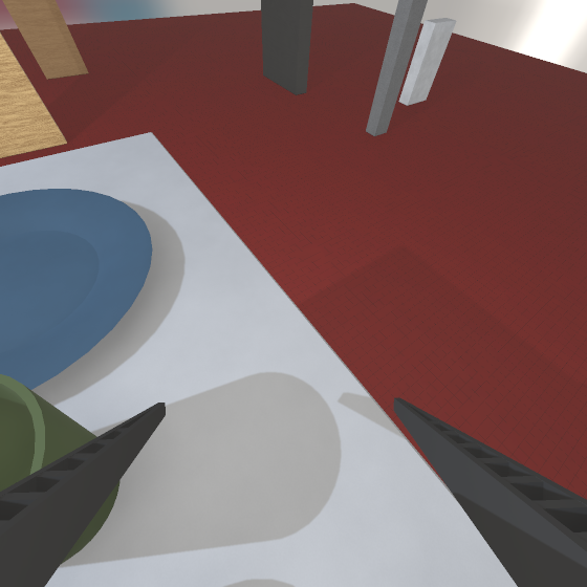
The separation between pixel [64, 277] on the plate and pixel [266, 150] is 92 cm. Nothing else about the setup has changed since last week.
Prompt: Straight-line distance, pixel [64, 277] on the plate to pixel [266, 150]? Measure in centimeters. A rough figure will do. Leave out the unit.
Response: 92

